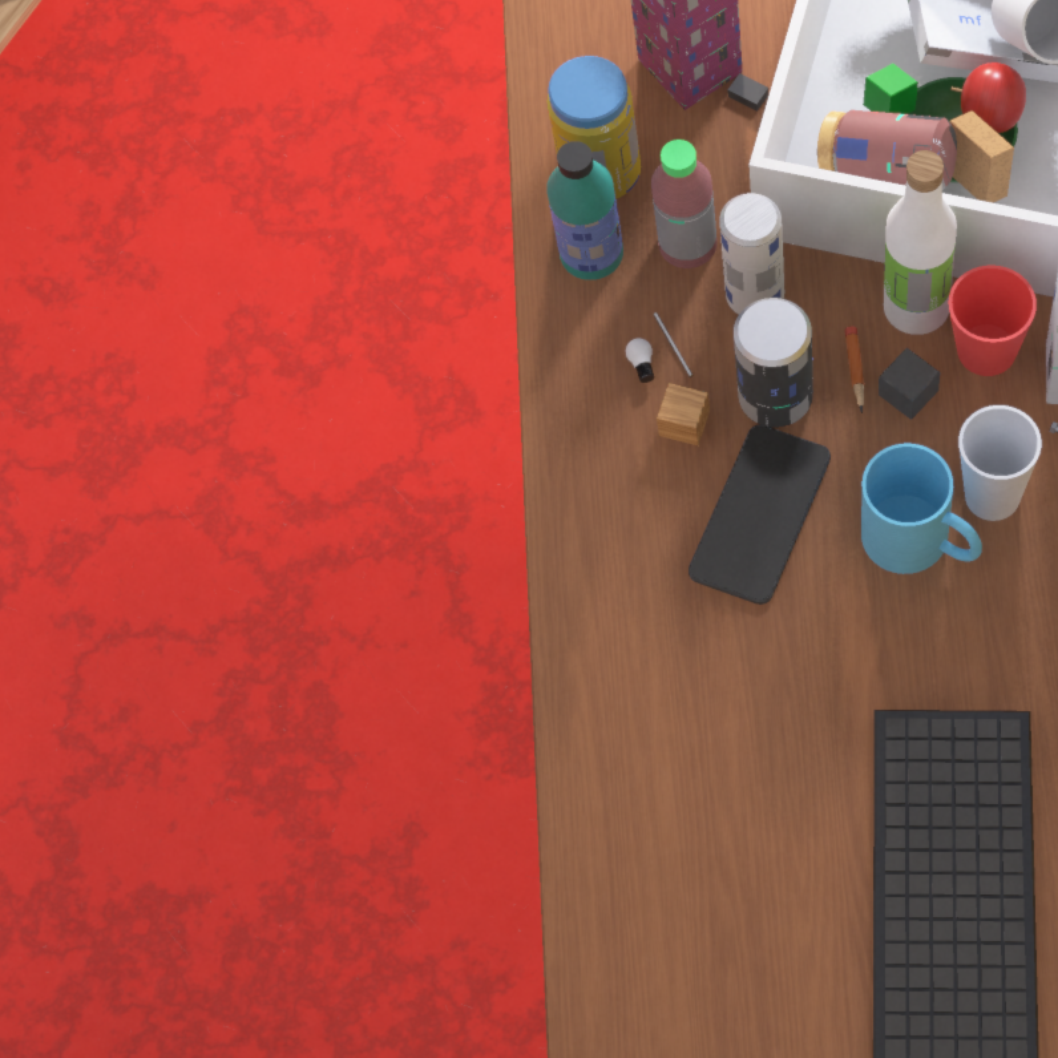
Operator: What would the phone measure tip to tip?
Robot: 0.16 m
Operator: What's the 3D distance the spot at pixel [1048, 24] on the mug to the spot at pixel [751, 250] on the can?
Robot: 0.38 m
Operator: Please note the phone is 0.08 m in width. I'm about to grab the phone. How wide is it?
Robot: 0.08 m
